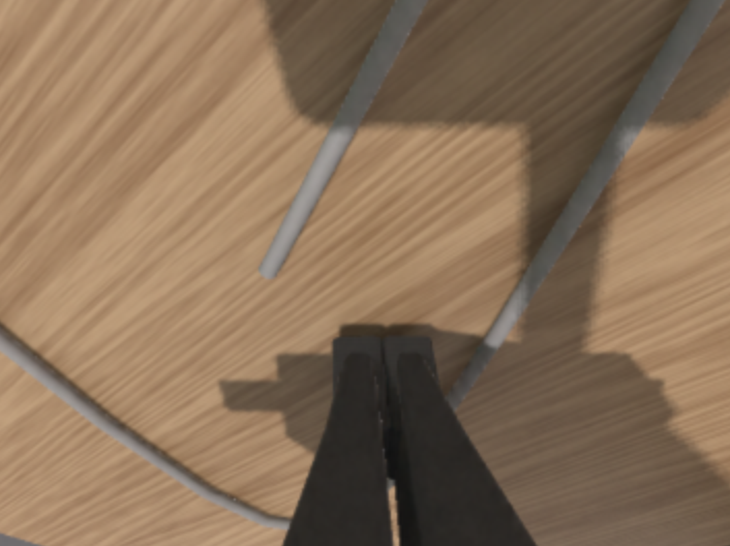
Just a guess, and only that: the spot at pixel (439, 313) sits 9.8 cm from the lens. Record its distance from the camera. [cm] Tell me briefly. I'd estimate 11.8 cm.
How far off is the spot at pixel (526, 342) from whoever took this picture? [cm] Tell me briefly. That's 12.6 cm.
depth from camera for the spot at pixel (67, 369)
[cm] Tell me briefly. The camera is 12.6 cm from the spot at pixel (67, 369).
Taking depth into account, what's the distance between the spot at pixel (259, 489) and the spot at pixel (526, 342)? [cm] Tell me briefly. About 9.8 cm apart.
